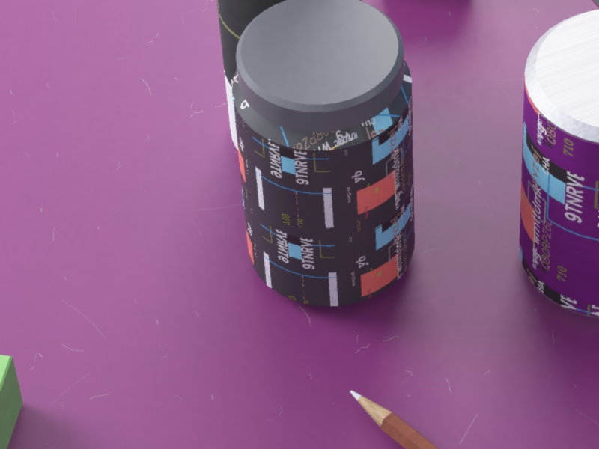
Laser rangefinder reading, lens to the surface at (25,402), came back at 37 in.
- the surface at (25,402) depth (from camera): 37 in.
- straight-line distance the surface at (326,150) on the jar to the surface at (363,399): 4.1 in.
